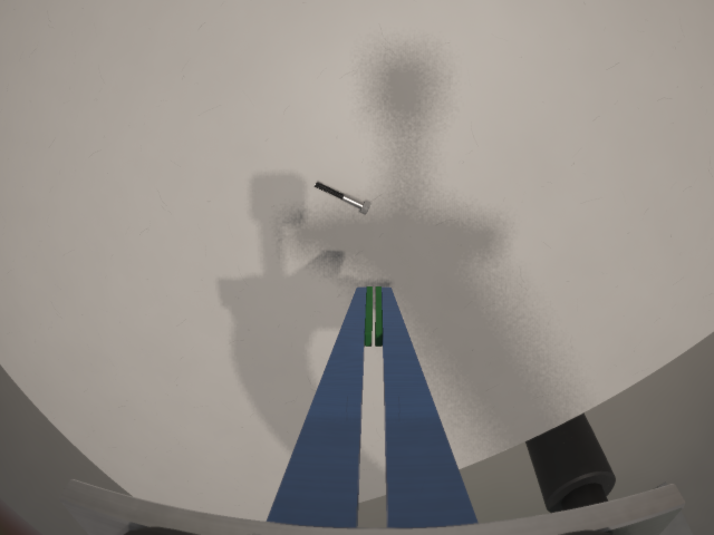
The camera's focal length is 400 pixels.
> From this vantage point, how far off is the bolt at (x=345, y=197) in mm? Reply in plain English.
252 mm, roughly.
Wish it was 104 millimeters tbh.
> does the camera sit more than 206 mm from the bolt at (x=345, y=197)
Yep
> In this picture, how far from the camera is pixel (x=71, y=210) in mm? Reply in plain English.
Maybe 274 mm.
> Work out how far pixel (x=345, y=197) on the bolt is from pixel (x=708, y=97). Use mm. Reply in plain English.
My estimate is 291 mm.
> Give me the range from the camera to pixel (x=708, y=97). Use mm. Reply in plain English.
Roughly 200 mm from the viewpoint.
